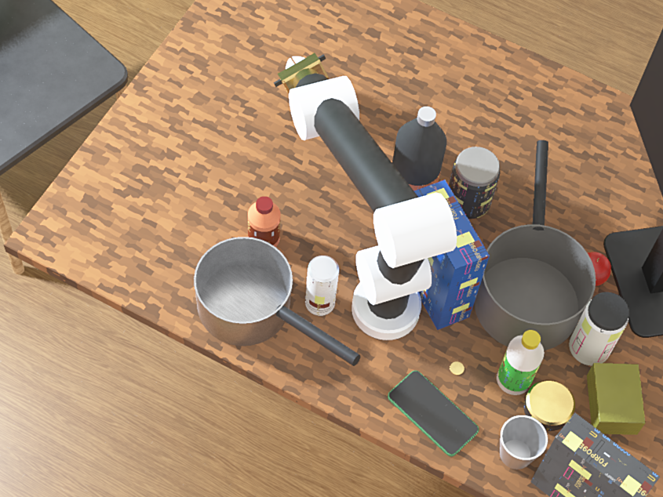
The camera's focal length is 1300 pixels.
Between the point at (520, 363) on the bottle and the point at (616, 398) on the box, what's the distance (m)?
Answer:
0.19
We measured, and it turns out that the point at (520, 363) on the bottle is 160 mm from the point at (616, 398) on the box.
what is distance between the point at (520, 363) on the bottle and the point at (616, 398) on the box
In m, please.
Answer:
0.16
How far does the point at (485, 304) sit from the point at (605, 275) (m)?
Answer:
0.21
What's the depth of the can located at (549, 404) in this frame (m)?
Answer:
1.88
